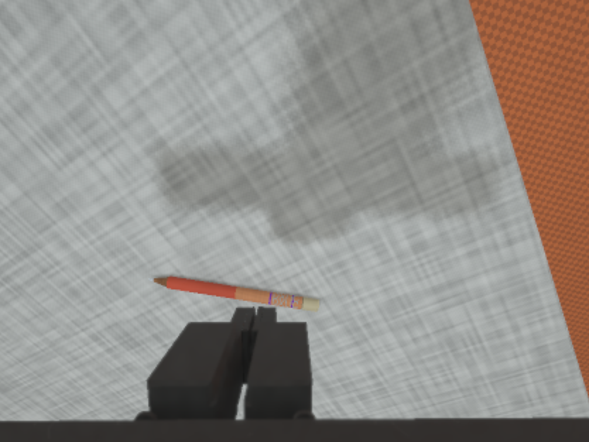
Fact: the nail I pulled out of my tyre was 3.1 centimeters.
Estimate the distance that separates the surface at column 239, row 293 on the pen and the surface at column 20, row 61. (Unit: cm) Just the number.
18.3
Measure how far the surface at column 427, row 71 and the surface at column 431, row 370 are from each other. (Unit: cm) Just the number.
22.3
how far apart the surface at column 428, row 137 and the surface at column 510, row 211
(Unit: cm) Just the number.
7.1
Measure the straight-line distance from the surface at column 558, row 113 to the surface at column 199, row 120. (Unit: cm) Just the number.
98.5
